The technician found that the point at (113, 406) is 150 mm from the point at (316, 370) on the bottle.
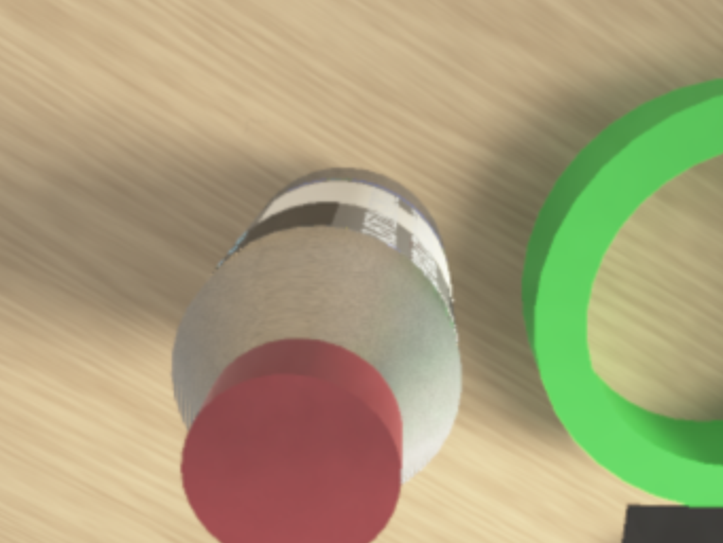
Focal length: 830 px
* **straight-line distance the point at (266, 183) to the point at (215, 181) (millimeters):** 14
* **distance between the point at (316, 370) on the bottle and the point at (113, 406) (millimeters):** 150
